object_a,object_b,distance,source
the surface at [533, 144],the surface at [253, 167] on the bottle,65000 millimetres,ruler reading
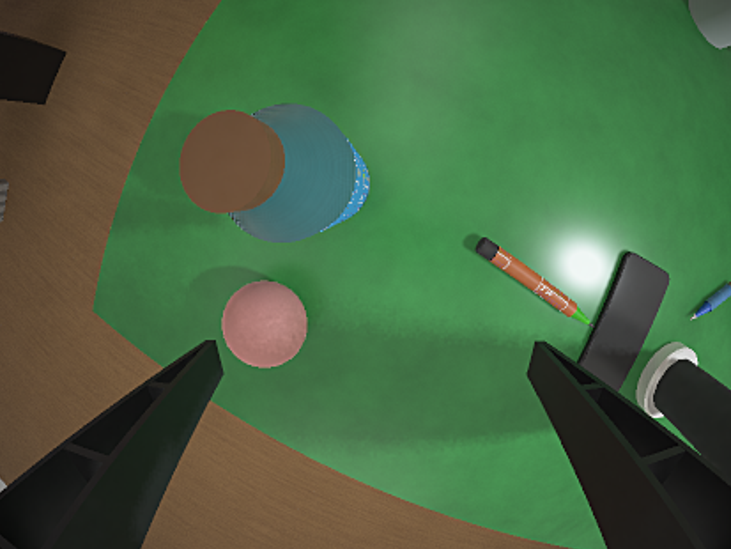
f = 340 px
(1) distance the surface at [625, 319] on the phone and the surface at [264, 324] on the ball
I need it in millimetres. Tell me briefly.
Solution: I get 316 millimetres.
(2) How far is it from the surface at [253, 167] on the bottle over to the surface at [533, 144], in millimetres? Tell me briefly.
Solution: 65000 millimetres can't be right. It looks like about 237 millimetres.
